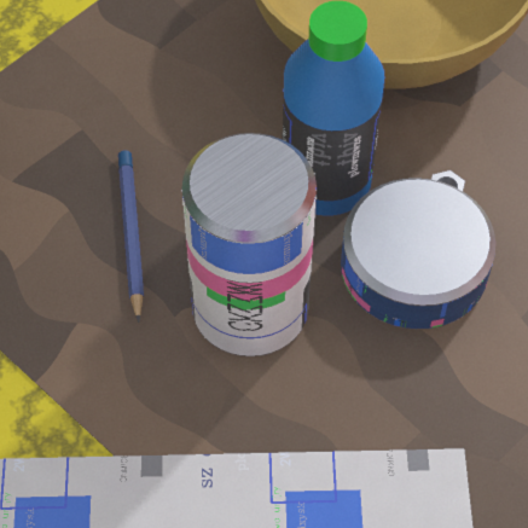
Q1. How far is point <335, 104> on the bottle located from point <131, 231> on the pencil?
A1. 148 mm.

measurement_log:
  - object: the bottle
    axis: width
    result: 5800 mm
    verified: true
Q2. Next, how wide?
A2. That 5800 mm doesn't fit this picture. I'd estimate 52 mm.

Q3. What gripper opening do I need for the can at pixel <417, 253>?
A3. 83 mm.

